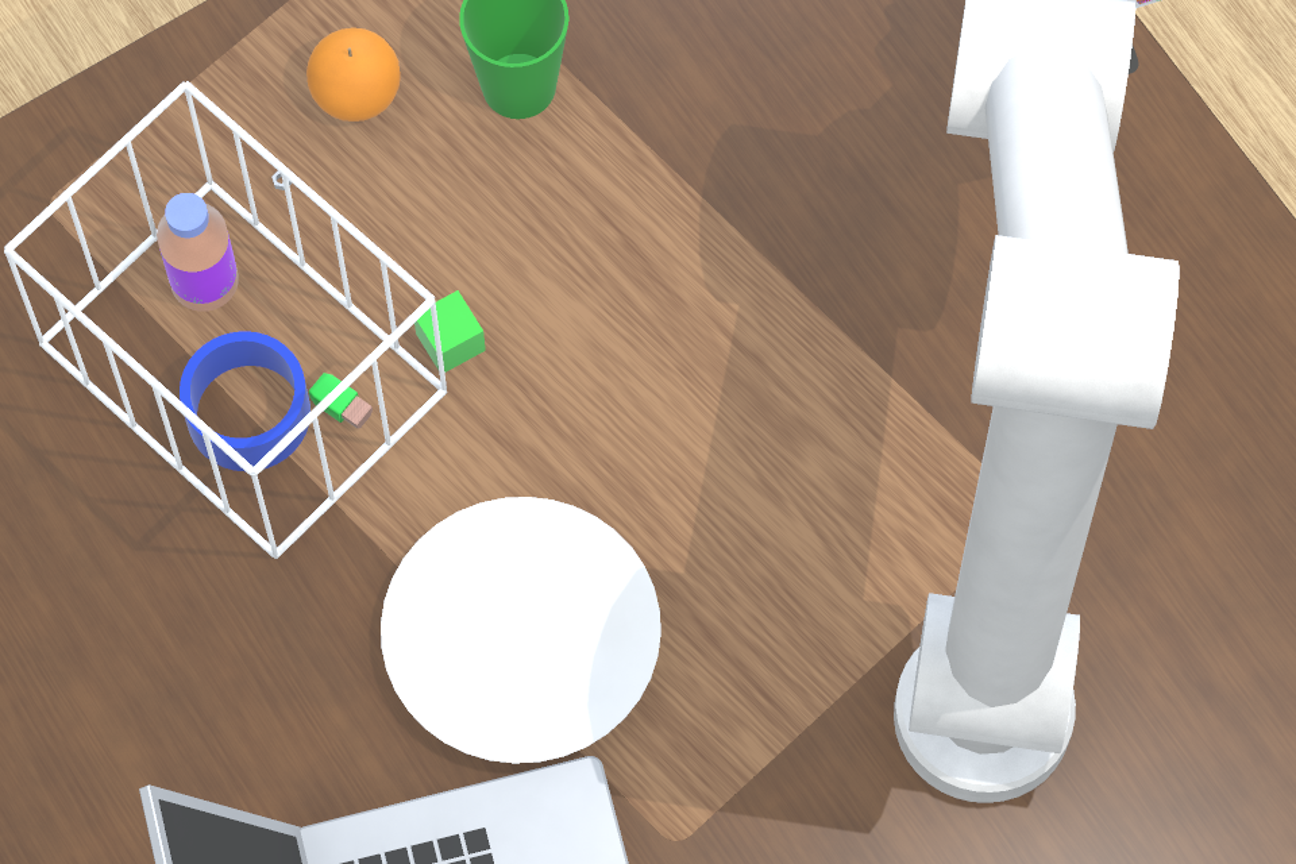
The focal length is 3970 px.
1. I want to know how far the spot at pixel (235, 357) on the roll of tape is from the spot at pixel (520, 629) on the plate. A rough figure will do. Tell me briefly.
0.3 meters
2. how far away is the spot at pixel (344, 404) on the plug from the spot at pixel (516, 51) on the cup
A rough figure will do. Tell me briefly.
It comes to 0.3 meters.
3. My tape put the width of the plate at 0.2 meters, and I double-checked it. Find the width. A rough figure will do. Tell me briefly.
Using the given value, 0.2 meters.
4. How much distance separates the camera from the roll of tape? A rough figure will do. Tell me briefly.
Depth: 2.9 meters.
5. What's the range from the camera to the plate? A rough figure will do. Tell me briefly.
2.9 meters from the camera.
